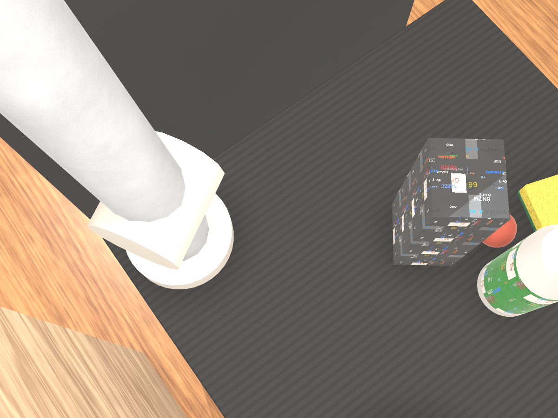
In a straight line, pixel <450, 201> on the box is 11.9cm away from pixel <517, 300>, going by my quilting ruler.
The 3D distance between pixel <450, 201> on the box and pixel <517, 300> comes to 11.9cm.
